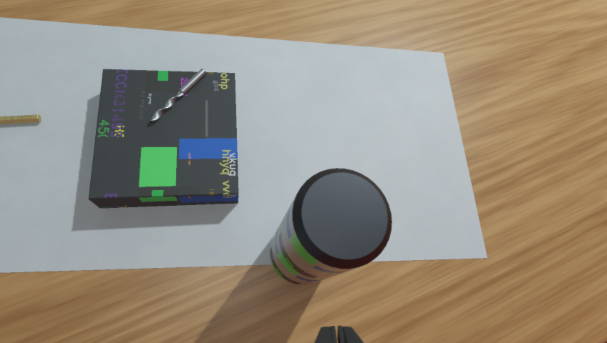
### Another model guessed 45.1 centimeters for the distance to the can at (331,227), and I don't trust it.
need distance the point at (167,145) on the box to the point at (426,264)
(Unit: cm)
24.2 centimeters

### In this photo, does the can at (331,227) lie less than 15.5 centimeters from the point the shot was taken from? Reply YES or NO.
NO

